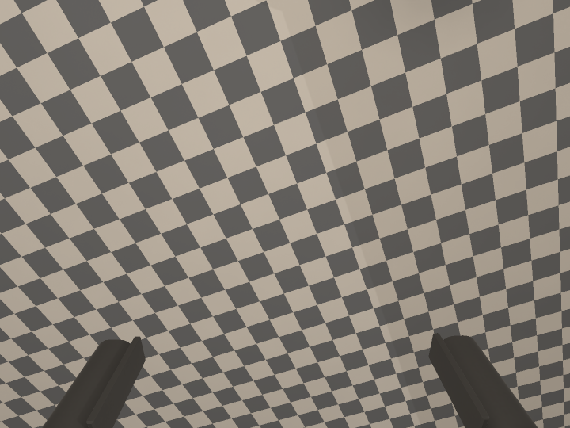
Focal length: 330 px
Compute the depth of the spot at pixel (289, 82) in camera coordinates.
About 0.221 m
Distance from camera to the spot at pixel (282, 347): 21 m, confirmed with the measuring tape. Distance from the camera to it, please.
That 21 m doesn't fit this picture. I'd estimate 0.326 m.
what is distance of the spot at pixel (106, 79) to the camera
About 0.218 m
